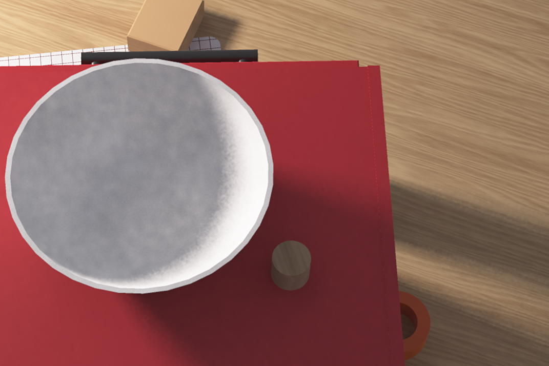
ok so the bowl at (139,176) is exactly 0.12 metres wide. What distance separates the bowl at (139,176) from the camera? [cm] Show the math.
Physical span ≈ 12.0 cm (given)
Opposite edges: (5, 175), (272, 175)
Apparent span = 272 − 5 = 267 px
Focal length ≈ 1530 px
Distance from the camera = focal length × physical span ÷ apparent span = 1530 × 12.0 ÷ 267 = 68.8 cm
